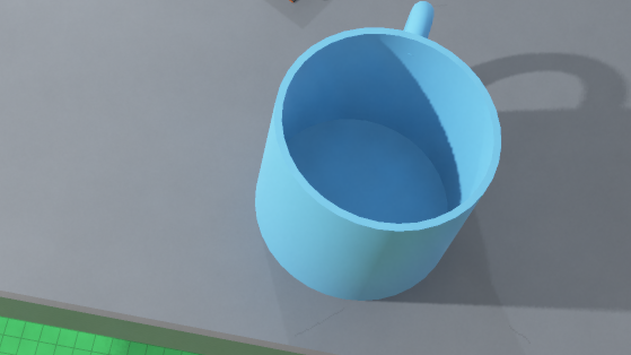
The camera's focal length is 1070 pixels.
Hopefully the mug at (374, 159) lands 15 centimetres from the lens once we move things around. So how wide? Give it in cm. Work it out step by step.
Depth ≈ 44.5 cm
Endpoints: (261, 232), (484, 86)
Size in the image = √((484 - 261)² + (232 - 86)²) = 267 px
Actual size = depth × size in the image / focal length = 44.5 × 267 / 1070 = 11.1 cm
